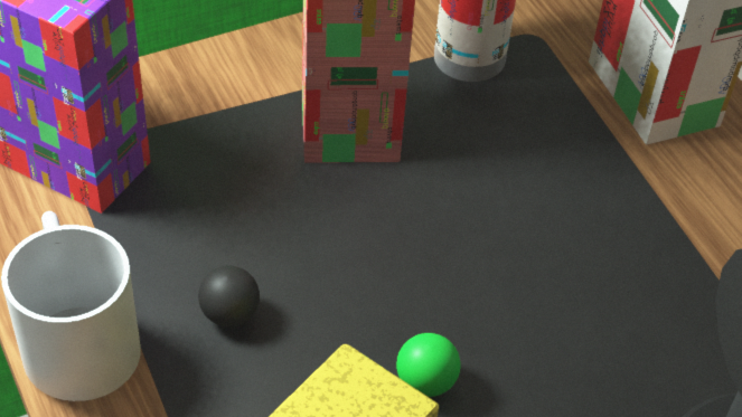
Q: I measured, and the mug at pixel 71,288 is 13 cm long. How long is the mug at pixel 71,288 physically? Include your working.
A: True size ≈ 13.0 cm (given)
So the length is 13.0 cm.
